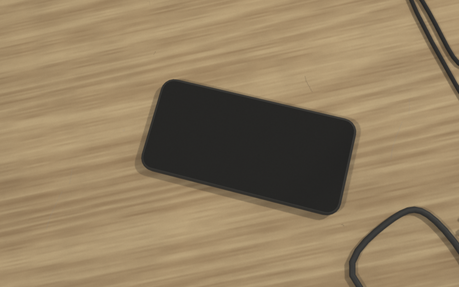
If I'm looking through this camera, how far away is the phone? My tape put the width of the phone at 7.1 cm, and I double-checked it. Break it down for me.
Real span = 7.1 cm (as stated)
Endpoints: (237, 193), (261, 99)
Apparent span = √((261 - 237)² + (193 - 99)²) = 97 px
Focal length ≈ 470 px
Distance from the camera = focal length · real span / apparent span = 470 · 7.1 / 97 = 34.4 cm
